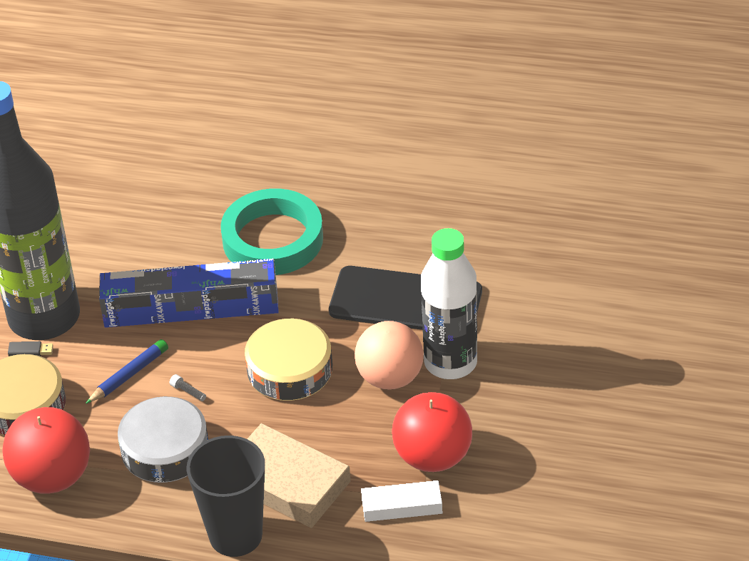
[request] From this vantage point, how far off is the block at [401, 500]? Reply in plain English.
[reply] The distance from the camera to the block at [401, 500] is 6.5 feet.
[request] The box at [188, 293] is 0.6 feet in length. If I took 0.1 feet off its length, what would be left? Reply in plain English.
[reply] That comes to 0.5 feet.
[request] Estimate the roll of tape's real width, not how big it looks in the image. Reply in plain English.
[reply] The width of the roll of tape is 0.4 feet.
